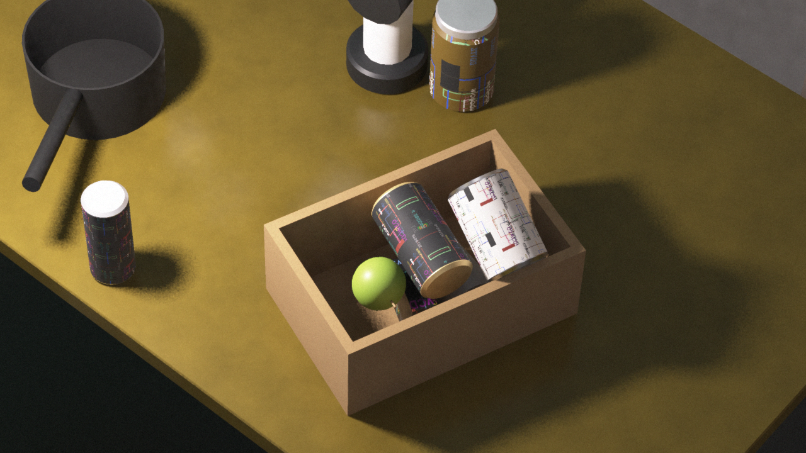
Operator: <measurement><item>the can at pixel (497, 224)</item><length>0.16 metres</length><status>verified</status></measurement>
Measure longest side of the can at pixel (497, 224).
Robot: 0.16 metres
